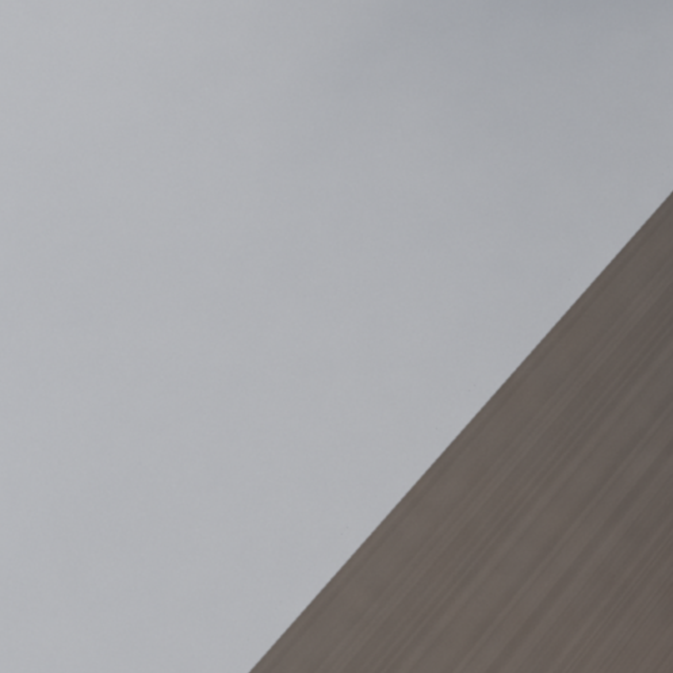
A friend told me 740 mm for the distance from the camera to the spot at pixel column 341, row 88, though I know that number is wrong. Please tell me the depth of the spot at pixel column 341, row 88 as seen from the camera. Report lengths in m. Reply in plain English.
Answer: Looks like 0.638 m.
